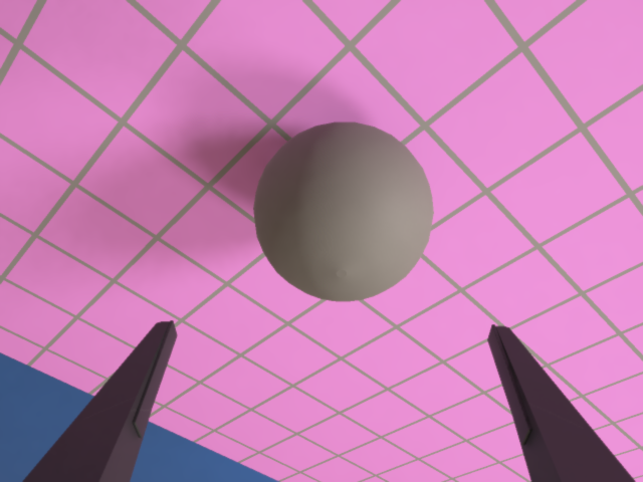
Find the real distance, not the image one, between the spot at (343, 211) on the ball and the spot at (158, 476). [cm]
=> It comes to 242.6 cm.
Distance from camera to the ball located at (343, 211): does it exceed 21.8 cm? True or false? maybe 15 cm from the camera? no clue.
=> false
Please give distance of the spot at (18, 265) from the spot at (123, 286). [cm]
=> 5.5 cm
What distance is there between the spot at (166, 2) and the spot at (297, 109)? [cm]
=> I get 5.9 cm.
